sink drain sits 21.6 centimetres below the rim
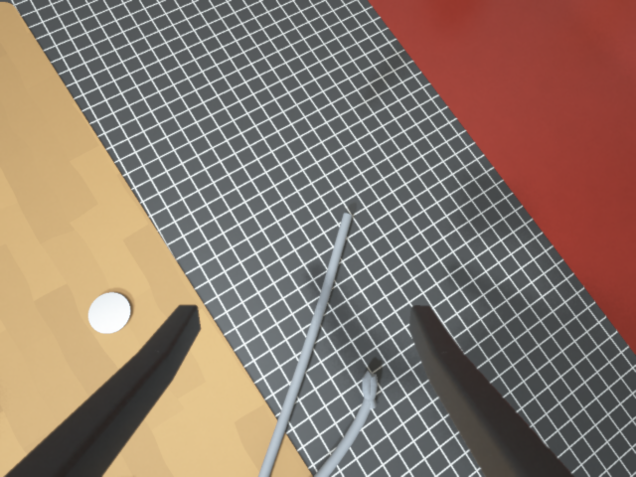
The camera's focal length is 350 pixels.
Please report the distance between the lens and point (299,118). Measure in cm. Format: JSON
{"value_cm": 21.9}
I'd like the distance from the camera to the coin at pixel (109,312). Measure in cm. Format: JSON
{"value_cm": 18.3}
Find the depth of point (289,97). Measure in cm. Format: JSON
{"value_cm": 22.2}
